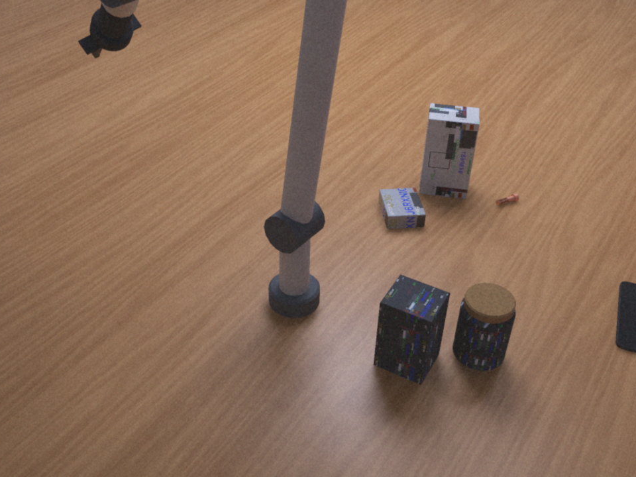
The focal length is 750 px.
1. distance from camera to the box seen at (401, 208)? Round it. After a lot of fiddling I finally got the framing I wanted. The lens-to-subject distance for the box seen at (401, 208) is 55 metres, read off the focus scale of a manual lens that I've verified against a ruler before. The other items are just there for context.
About 1.34 metres, going by the photo. Is 55 metres a typo?
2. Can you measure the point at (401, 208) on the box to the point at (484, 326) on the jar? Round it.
0.37 metres
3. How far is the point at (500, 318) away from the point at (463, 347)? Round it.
0.08 metres
